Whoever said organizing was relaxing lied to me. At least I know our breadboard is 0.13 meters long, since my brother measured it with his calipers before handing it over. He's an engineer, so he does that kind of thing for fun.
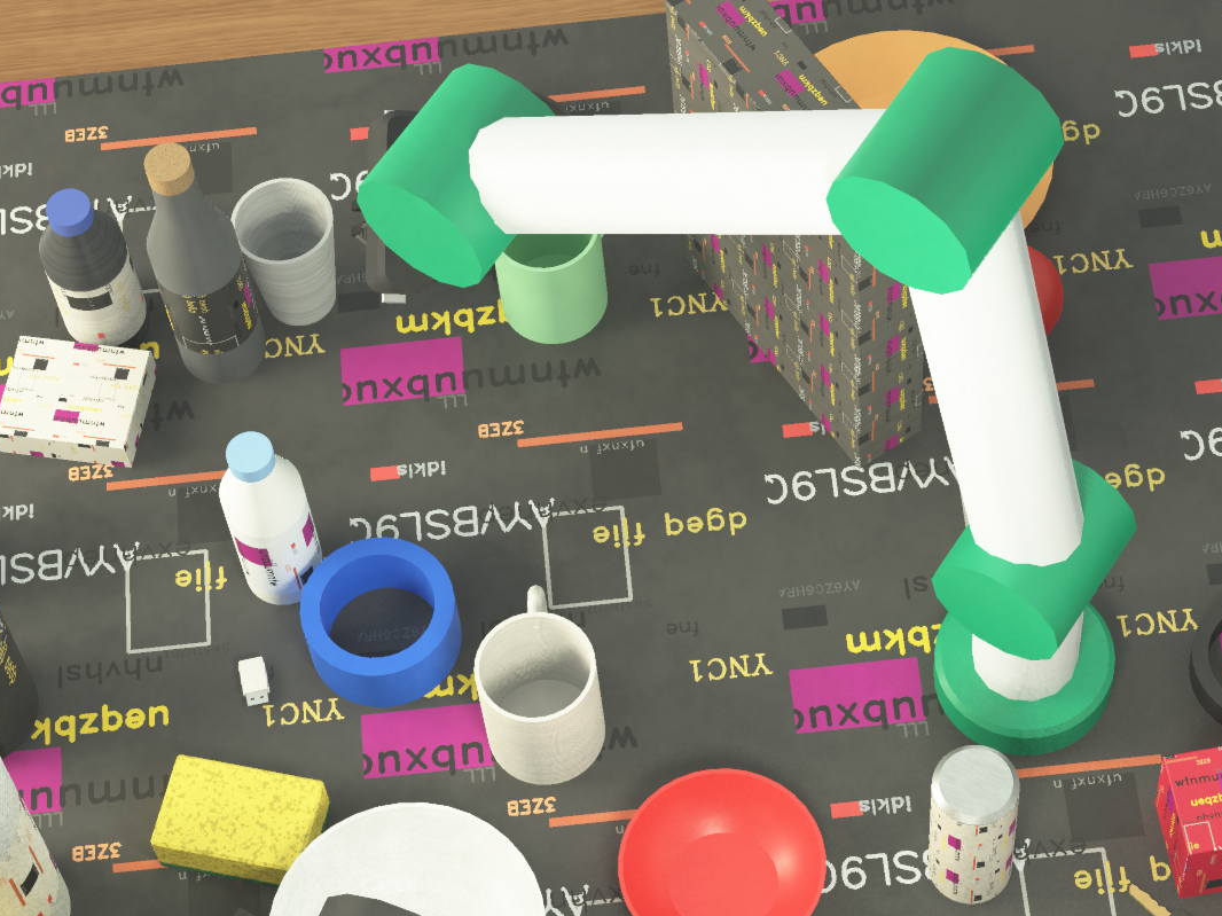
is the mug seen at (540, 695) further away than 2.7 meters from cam No.
